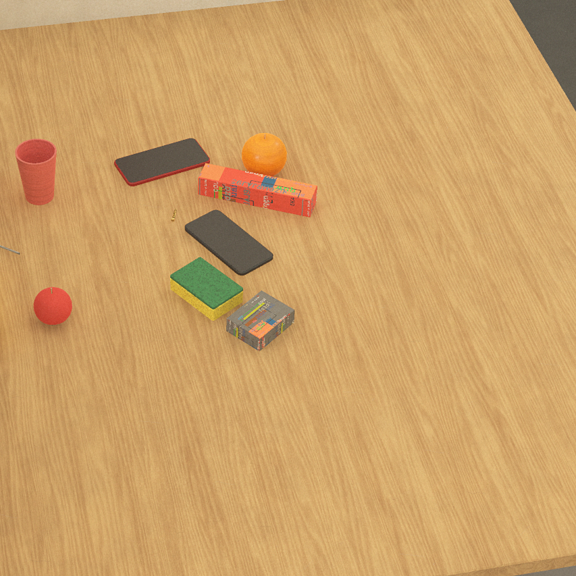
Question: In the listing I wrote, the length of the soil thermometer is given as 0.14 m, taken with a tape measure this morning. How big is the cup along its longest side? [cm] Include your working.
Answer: Distance from the camera ≈ 274.0 cm
Endpoints: (35, 138), (35, 204)
Span in pixels = 204 − 138 = 66 px
Focal length ≈ 1620 px
Actual span = distance from the camera × span in pixels ÷ focal length = 274.0 × 66 ÷ 1620 = 11.2 cm
